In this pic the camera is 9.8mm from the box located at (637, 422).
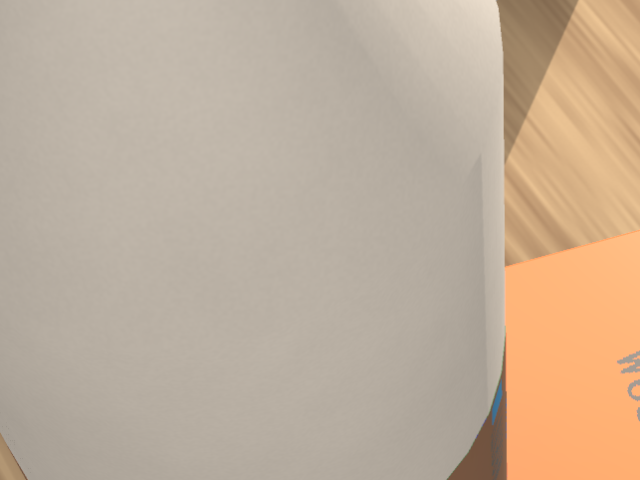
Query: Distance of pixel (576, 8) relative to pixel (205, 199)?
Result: About 337mm.
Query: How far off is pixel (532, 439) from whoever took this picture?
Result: About 442mm.
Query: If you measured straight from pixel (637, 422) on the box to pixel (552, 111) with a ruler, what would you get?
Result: About 113mm.
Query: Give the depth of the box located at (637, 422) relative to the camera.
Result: I think there's been a mix-up: it looks like 442mm, not 9.8mm.
